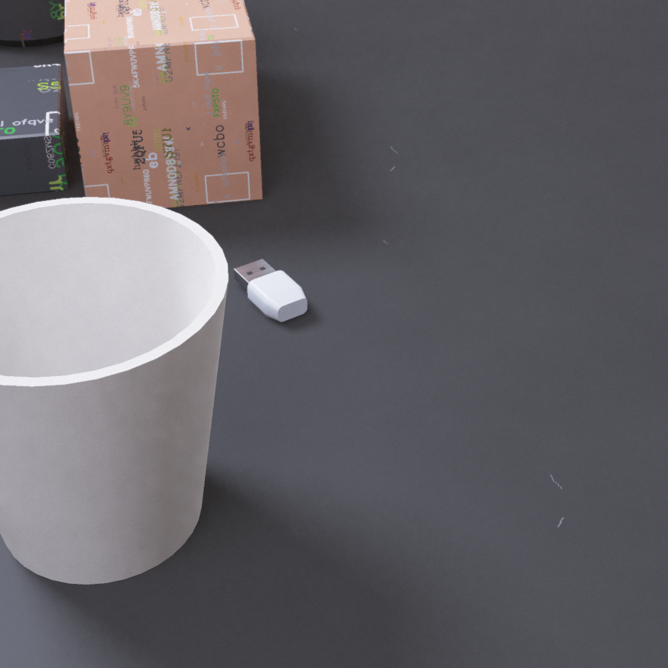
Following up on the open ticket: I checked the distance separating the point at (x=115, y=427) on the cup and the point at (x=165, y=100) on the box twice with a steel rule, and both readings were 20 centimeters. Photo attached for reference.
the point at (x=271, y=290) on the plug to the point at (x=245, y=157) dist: 7.6 centimeters.
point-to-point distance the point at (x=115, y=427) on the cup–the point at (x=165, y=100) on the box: 20 centimeters.
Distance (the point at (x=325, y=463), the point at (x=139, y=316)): 7.1 centimeters.
